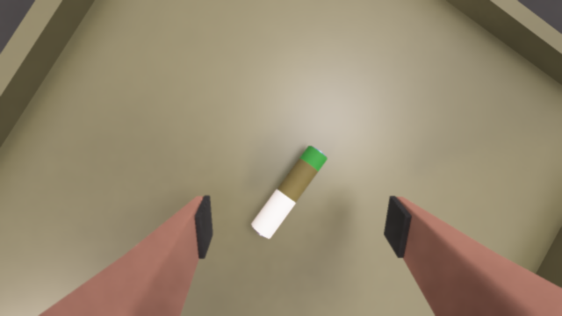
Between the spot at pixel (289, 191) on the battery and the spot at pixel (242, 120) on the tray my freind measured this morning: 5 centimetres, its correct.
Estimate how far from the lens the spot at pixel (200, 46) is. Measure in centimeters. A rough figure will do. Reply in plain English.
17 centimetres from the camera.
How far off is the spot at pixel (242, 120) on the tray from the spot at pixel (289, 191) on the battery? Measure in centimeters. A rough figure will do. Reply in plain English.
5 centimetres, as you mentioned.
